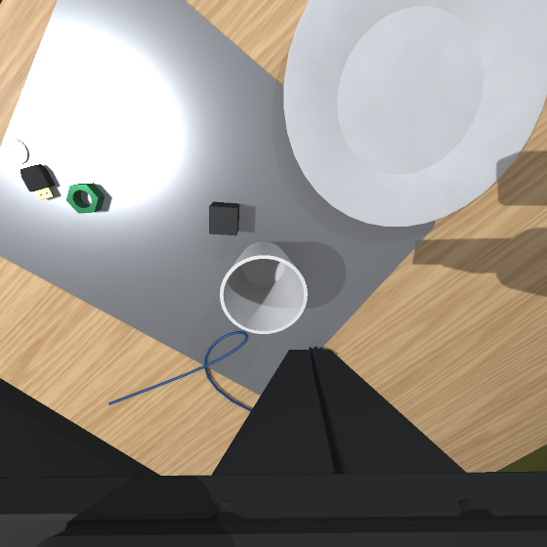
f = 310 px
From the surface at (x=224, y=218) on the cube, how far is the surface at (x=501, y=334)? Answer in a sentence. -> The distance is about 362 mm.
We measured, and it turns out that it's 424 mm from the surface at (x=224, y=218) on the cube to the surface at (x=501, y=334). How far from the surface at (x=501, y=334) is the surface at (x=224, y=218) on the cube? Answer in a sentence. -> It comes to 424 mm.
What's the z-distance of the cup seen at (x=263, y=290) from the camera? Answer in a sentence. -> The camera is 379 mm from the cup seen at (x=263, y=290).
